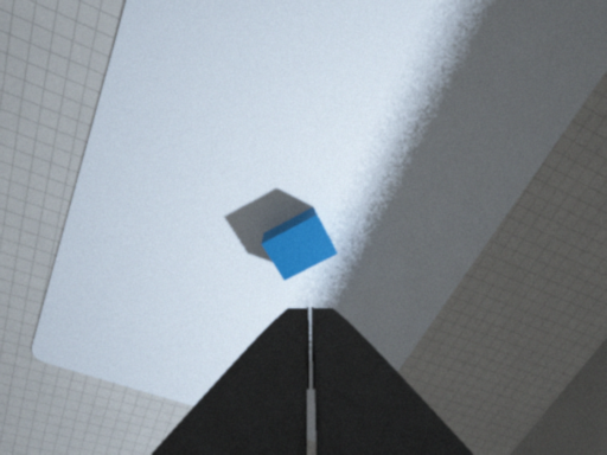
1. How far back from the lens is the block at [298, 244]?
0.258 meters
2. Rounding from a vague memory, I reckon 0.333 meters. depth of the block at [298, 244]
0.258 meters
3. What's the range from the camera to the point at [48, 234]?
0.273 meters
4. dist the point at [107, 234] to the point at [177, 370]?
0.168 meters
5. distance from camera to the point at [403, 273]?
0.308 meters
